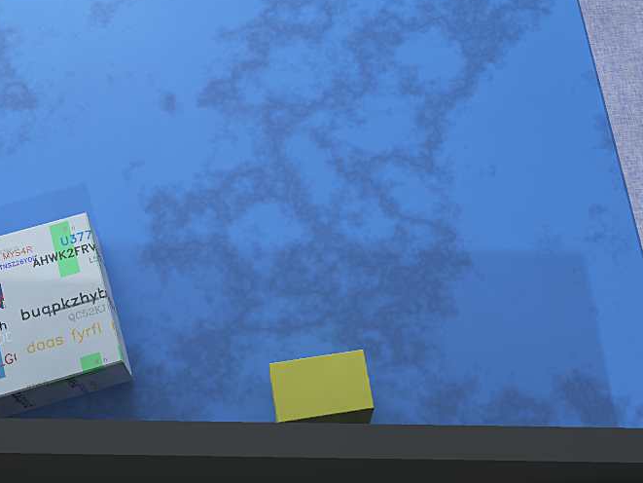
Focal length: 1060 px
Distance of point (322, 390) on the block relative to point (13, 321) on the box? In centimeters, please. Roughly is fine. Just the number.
14
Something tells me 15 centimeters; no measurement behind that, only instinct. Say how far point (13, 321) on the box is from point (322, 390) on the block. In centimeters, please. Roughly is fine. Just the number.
14
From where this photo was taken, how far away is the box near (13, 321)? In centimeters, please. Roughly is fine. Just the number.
47
